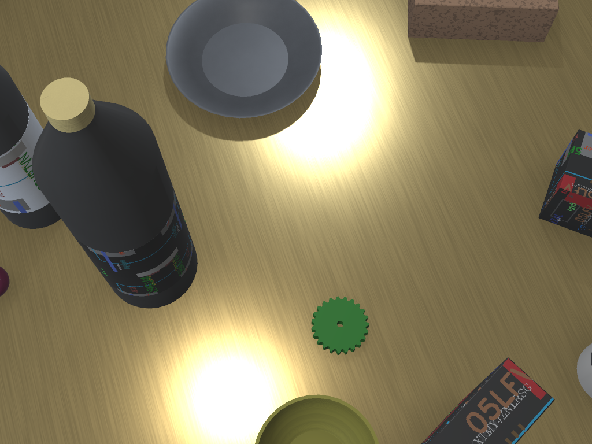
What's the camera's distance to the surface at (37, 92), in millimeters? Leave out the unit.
858
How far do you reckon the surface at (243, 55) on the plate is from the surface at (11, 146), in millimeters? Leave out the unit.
295
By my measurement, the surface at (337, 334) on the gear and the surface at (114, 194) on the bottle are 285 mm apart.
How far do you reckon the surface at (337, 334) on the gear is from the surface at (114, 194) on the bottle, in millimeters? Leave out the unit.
285
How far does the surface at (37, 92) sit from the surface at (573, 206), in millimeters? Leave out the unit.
556
